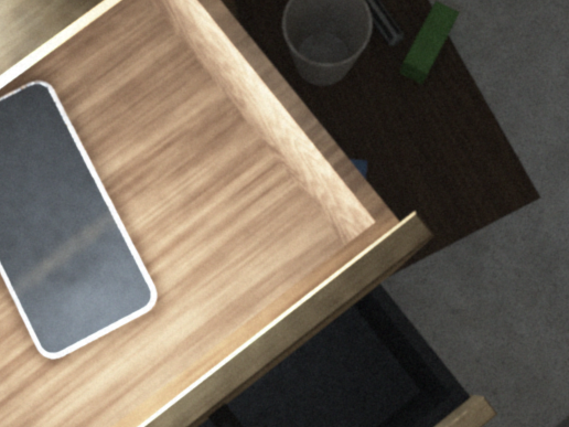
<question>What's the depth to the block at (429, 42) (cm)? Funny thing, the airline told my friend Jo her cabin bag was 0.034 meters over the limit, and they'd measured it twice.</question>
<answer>around 100.9 centimeters</answer>
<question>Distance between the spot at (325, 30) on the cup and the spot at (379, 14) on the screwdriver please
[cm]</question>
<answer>around 6.1 centimeters</answer>
